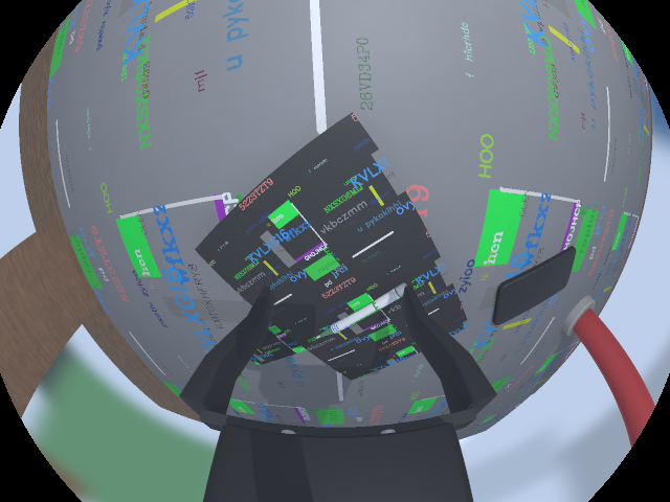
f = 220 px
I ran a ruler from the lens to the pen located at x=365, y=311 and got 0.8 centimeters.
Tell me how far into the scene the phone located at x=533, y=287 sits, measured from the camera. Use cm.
Close to 18.3 centimeters.

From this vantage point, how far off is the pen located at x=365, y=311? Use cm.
0.8 centimeters can't be right. It looks like about 17.4 centimeters.

